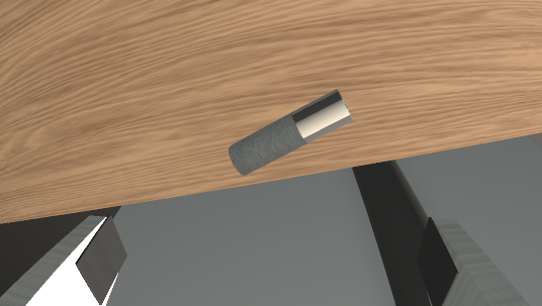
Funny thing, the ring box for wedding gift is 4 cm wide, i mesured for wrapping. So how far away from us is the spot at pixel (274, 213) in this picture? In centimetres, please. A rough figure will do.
57 cm

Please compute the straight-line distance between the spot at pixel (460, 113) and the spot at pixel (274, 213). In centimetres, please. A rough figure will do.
44 cm

